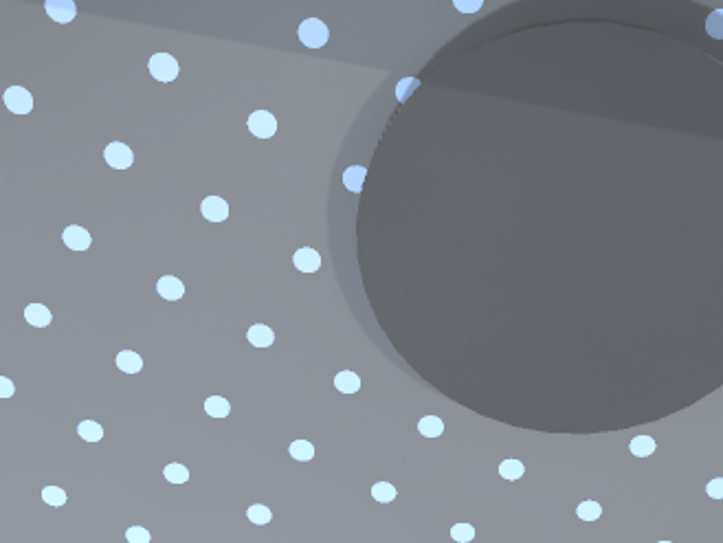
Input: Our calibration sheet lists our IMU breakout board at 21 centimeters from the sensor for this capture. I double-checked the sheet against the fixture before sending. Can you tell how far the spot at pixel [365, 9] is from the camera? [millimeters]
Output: Approx. 197 mm
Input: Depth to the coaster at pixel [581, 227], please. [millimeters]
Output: Approx. 205 mm
